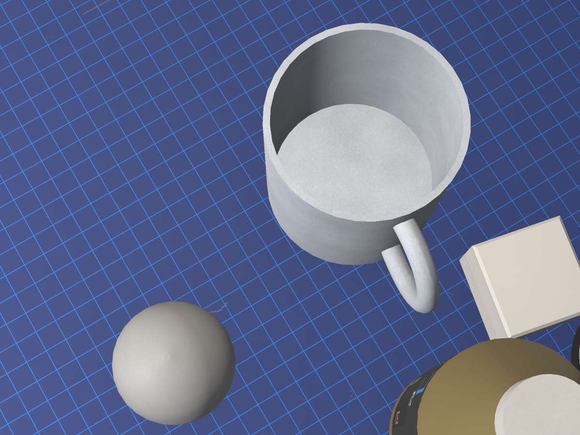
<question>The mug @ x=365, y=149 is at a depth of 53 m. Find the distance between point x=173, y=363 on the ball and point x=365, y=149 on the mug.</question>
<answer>15.3 cm.</answer>
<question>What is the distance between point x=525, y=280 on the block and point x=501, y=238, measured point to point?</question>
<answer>2.2 cm.</answer>
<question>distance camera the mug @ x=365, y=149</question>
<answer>About 53.2 cm, going by the photo. Is 53 m a typo?</answer>
